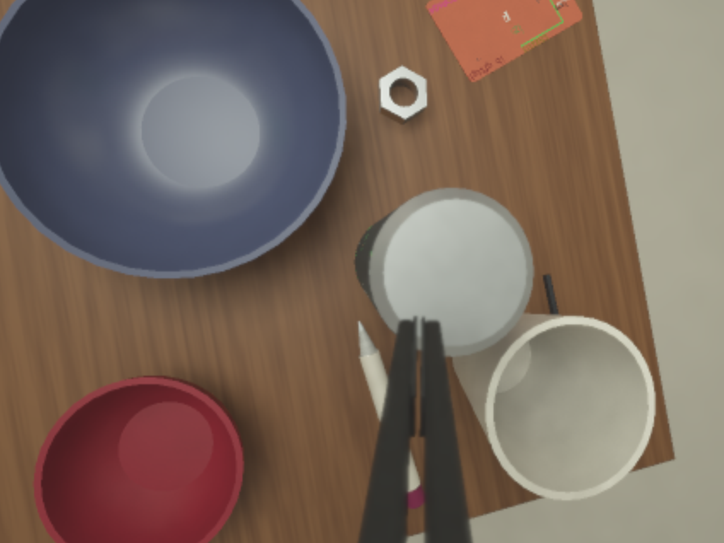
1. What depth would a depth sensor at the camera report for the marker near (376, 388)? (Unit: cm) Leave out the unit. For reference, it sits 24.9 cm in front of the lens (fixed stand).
24.9
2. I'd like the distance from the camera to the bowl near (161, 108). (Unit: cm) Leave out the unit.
24.4
